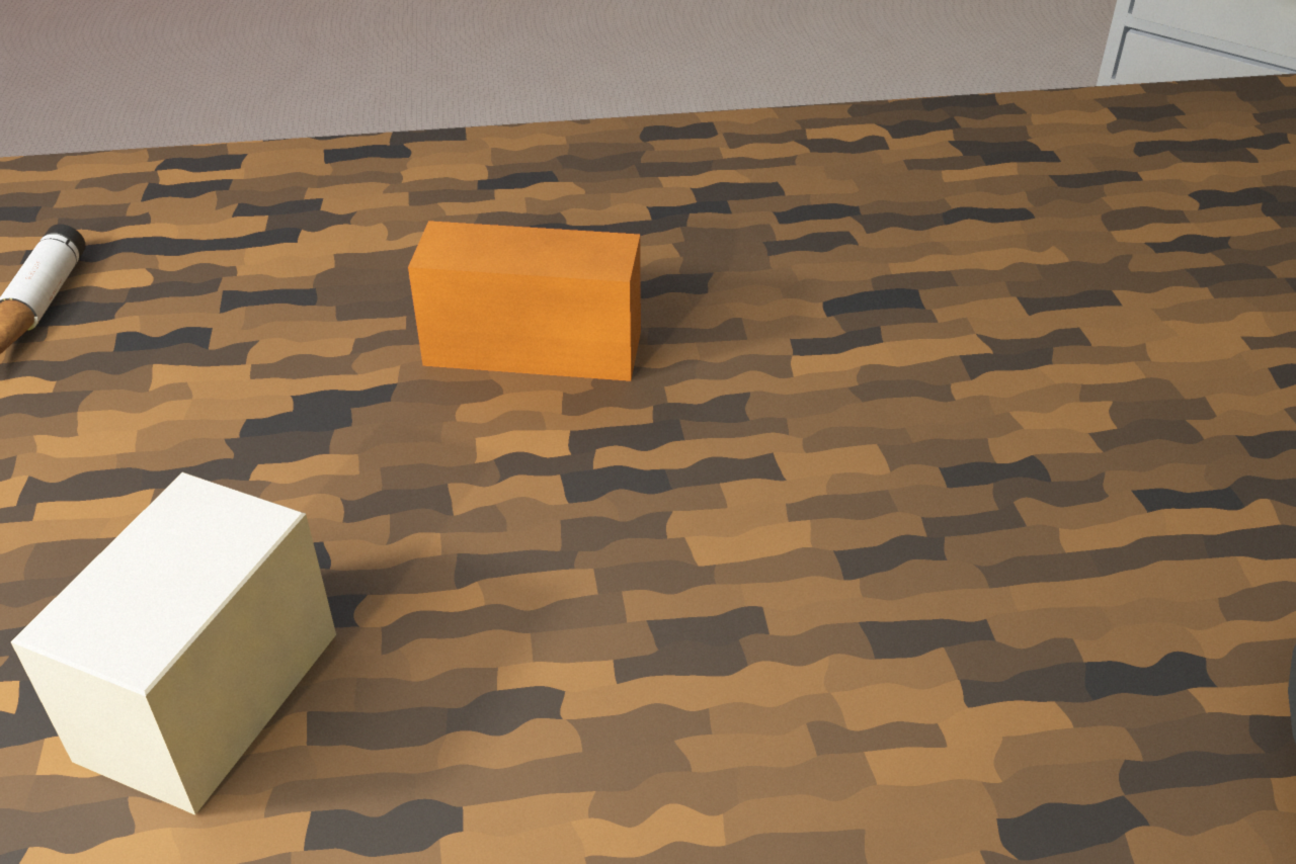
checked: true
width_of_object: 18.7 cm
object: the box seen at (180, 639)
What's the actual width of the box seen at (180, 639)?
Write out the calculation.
Physical span = 18.7 cm (as stated)
There's nothing to calculate: the width is 18.7 cm.
